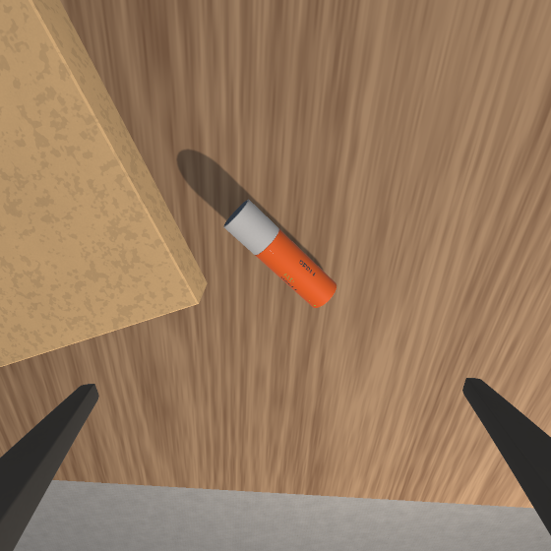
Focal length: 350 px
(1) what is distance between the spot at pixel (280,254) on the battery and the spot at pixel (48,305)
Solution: 12.3 centimetres
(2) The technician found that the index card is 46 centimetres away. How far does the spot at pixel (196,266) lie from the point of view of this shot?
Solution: 18.8 centimetres
